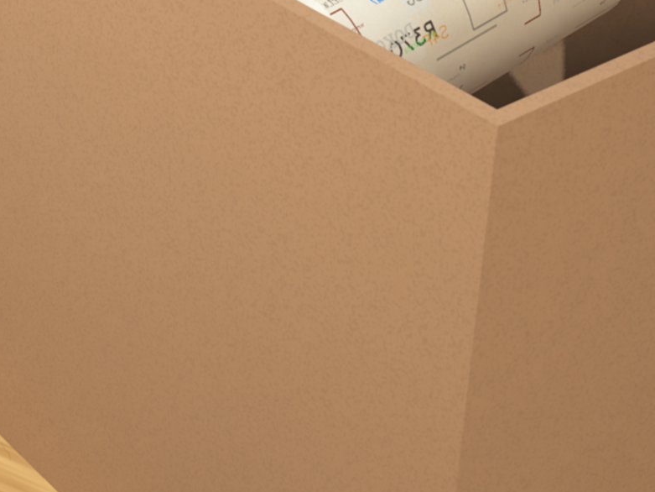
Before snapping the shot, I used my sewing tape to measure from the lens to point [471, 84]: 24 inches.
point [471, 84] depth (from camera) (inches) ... 24
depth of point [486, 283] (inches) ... 14.9
